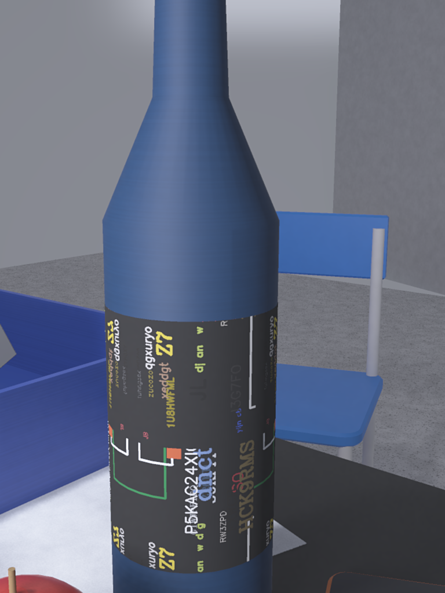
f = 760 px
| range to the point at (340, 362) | 351 centimeters |
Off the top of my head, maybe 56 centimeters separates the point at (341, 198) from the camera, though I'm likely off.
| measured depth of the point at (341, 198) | 591 centimeters |
